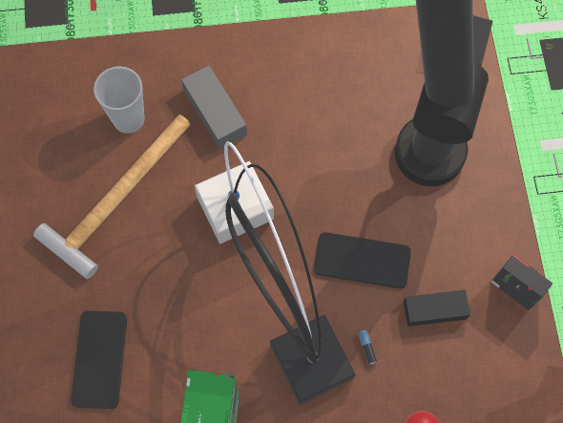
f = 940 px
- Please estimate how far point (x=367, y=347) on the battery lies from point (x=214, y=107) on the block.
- 45.2 cm
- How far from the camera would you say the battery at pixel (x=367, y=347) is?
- 141.6 cm
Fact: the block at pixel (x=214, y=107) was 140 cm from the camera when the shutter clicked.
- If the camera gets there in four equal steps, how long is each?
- 35 cm
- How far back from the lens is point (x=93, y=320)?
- 132.3 cm
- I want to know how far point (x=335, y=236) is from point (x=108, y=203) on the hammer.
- 33.2 cm
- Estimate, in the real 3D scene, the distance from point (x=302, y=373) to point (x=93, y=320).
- 30.2 cm
